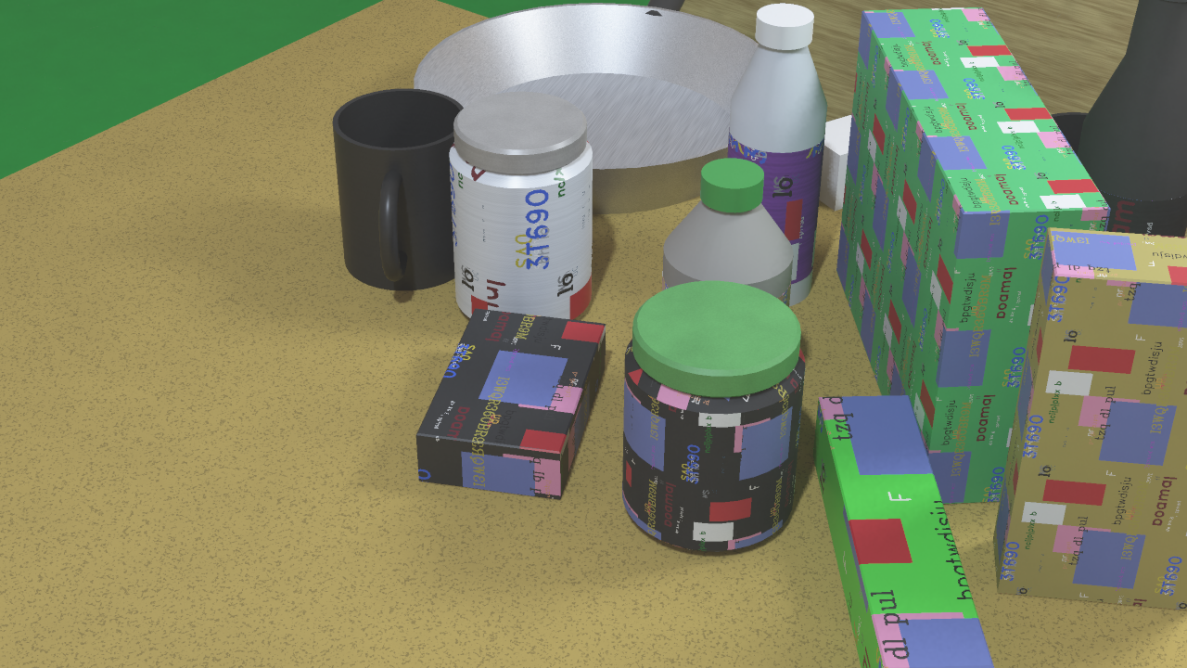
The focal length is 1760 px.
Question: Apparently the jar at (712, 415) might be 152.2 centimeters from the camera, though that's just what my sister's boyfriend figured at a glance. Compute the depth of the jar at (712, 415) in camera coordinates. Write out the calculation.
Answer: Physical span ≈ 12.6 cm
Endpoints: (705, 551), (719, 281)
Apparent span = √((719 − 705)² + (551 − 281)²) = 270 px
Distance = focal length × physical span / apparent span = 1760 × 12.6 / 270 = 82.1 cm
